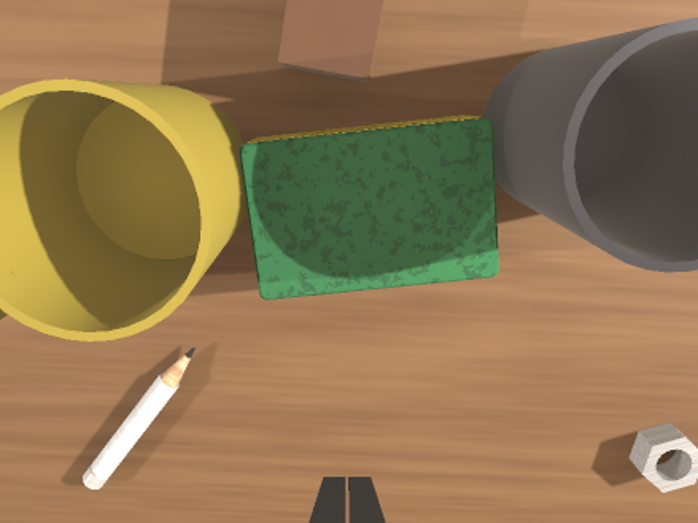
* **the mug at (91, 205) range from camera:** 261 millimetres
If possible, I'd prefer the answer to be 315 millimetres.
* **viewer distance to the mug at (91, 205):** 261 millimetres
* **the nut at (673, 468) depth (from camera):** 297 millimetres
